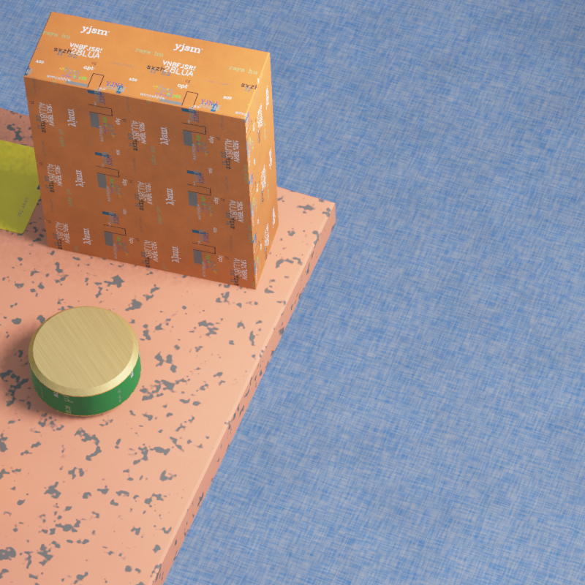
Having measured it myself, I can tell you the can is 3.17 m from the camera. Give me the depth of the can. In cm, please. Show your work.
Distance from the camera = 317.0 cm (your figure)
Answer: 317.0 cm
